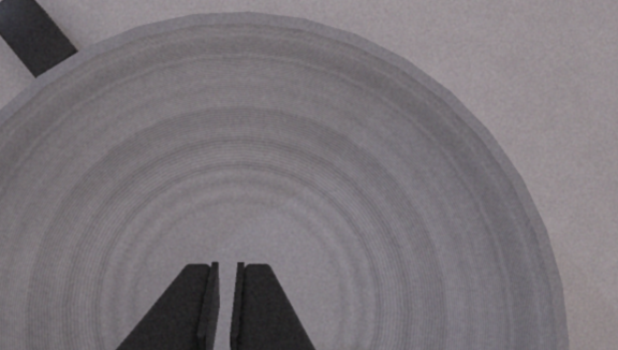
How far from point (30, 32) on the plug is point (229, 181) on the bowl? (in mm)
80 millimeters
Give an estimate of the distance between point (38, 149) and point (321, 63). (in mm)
81 millimeters
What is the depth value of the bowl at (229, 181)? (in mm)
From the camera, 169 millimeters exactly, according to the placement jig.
169 millimeters
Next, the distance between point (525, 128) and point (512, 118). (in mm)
6 millimeters
